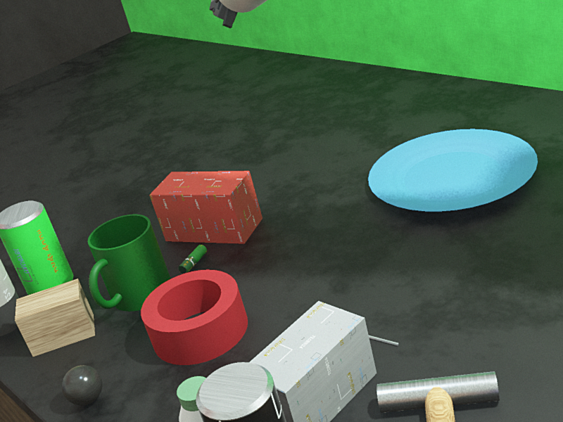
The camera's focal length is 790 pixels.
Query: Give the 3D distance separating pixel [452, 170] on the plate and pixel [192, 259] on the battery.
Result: 38.6 cm
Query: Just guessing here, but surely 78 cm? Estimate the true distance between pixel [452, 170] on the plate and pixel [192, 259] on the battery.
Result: 38.6 cm
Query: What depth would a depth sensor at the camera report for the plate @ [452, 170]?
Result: 111 cm
